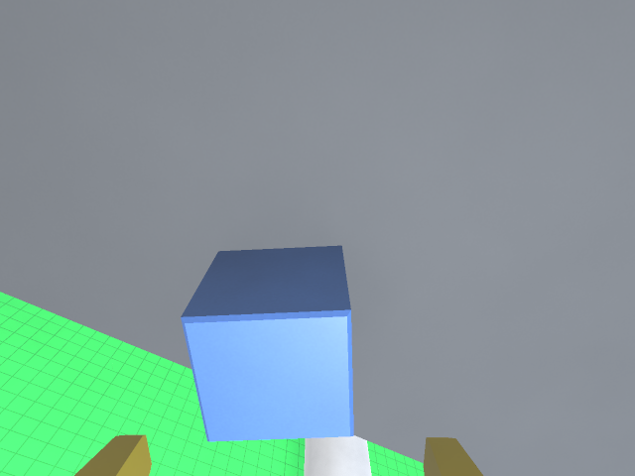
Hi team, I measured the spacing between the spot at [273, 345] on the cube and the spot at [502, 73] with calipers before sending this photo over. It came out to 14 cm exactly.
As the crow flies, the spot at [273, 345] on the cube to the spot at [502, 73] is 14 cm.
